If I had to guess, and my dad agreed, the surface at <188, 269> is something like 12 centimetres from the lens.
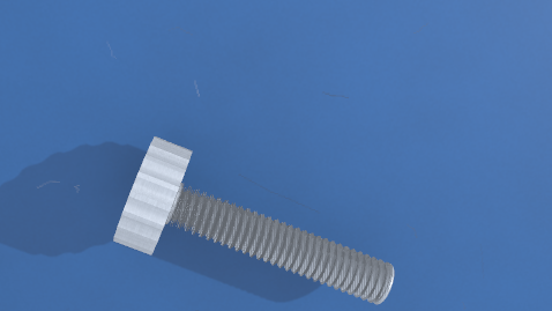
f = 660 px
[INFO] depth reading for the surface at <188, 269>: 15.8 centimetres
